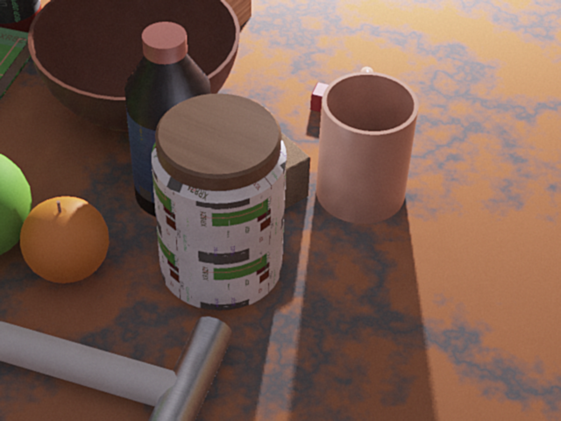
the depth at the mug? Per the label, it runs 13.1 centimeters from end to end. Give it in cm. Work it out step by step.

Real size = 13.1 cm (your figure)
Edge pixels: (352, 222), (375, 73)
Size in pixels = sqrt((375 - 352)^2 + (222 - 73)^2) = 151 px
Focal length: about 1080 px
Depth = focal length * real size / size in pixels = 1080 * 13.1 / 151 = 93.7 cm
